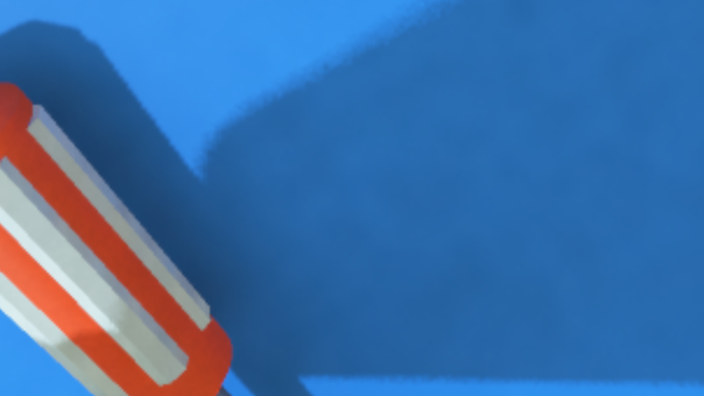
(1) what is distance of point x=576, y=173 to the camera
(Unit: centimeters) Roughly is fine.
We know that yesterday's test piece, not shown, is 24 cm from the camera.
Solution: The camera sees point x=576, y=173 at a depth of 11 cm.
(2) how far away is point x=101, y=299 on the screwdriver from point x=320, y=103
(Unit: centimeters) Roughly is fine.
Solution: Point x=101, y=299 on the screwdriver and point x=320, y=103 are 3 cm apart.
